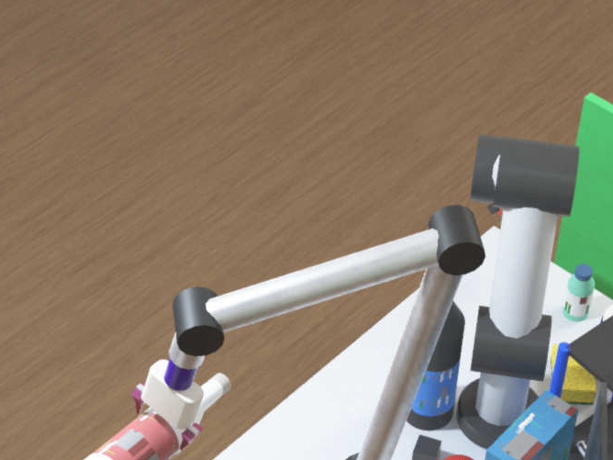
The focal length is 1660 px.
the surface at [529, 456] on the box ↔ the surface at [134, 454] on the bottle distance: 2 ft.
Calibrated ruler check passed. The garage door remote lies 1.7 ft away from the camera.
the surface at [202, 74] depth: 14 ft.
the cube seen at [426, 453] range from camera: 9 ft.
